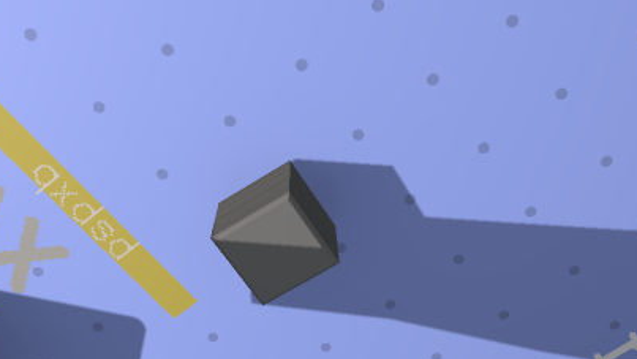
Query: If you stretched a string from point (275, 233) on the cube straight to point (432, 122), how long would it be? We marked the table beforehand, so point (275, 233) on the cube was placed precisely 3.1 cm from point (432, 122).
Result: 3.1 cm.
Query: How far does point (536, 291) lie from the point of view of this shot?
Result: 12.8 cm.
